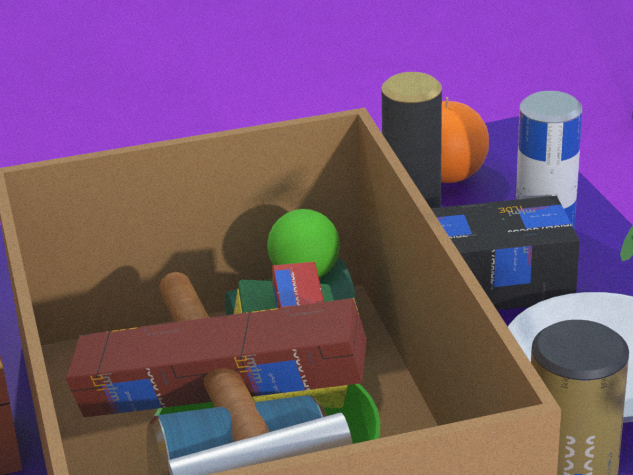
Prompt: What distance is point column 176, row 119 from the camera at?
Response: The camera is separated from point column 176, row 119 by 299.3 centimetres.

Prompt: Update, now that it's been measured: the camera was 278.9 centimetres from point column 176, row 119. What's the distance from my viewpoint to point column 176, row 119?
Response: Point column 176, row 119 has a depth from the camera of 278.9 centimetres.

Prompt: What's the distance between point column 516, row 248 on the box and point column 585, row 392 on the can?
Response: Taking depth into account, point column 516, row 248 on the box and point column 585, row 392 on the can are 23.2 centimetres apart.

